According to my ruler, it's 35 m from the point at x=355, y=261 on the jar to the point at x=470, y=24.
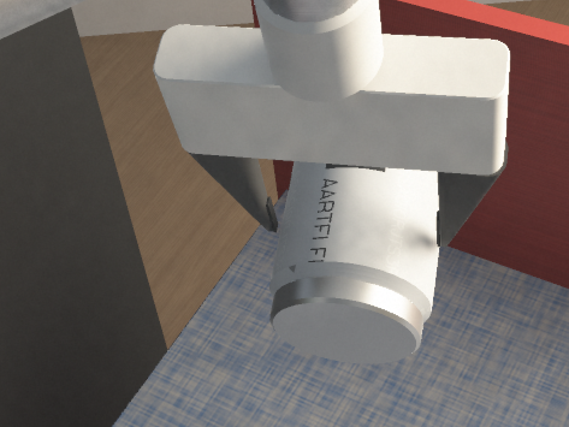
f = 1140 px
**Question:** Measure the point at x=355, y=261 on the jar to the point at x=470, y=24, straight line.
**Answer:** About 35.1cm, going by the photo. Is 35 m a typo?

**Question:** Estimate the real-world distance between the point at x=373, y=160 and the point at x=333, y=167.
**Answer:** 8.7cm

